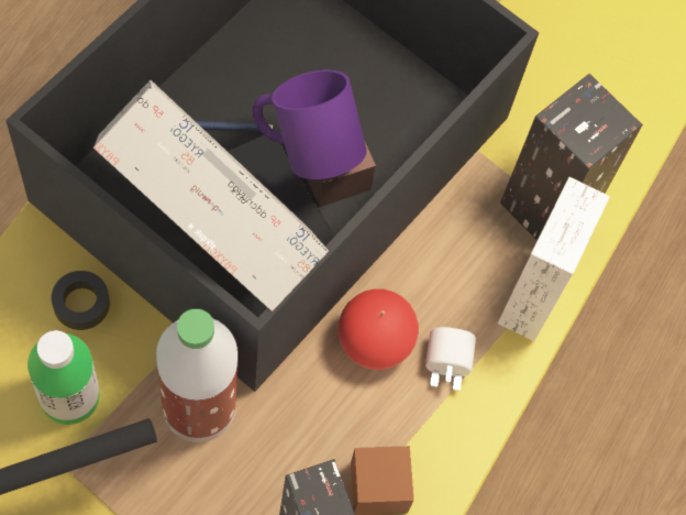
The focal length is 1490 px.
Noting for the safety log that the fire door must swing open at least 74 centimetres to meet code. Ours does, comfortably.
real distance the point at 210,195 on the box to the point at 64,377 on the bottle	21 centimetres.
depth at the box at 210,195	126 centimetres.
